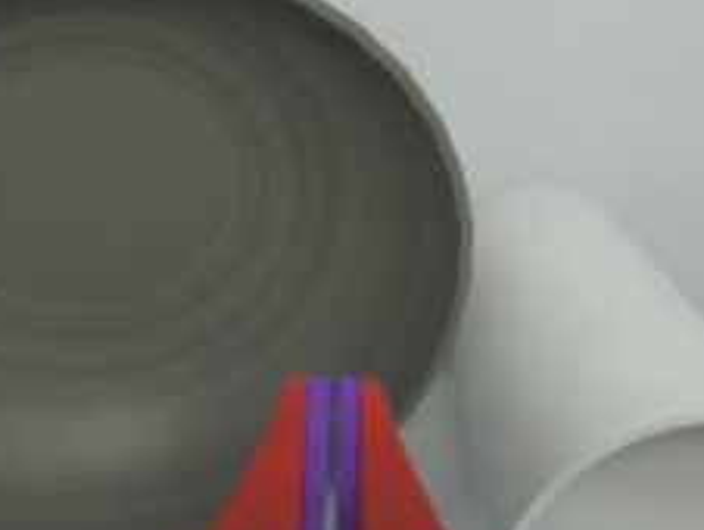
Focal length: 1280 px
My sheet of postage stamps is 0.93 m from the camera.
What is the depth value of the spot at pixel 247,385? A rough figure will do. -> Depth: 0.35 m.
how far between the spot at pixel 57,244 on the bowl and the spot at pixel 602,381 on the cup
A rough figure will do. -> The distance is about 0.14 m.
